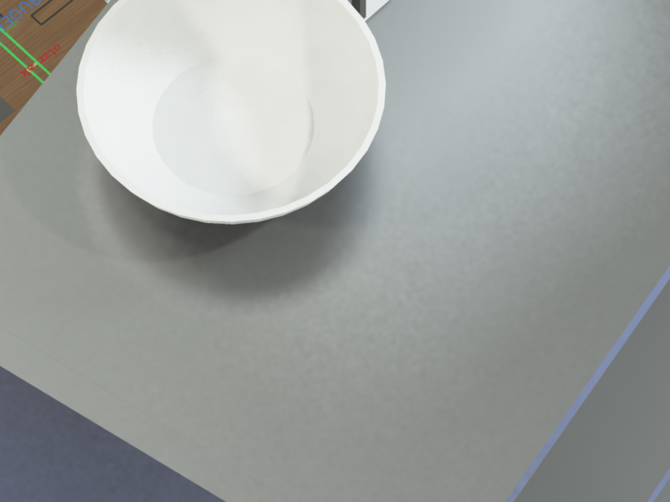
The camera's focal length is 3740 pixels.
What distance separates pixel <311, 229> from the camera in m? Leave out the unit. 1.62
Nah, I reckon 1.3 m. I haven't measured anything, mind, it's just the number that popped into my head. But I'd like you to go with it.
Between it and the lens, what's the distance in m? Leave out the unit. 1.62
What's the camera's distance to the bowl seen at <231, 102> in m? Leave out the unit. 1.64
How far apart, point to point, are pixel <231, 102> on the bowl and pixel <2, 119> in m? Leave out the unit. 1.39
